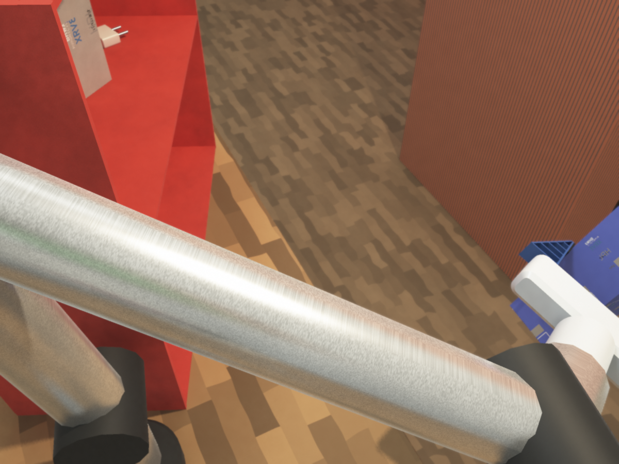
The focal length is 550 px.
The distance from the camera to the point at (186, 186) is 94cm.
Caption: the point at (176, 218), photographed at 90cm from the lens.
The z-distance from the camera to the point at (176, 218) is 90cm.
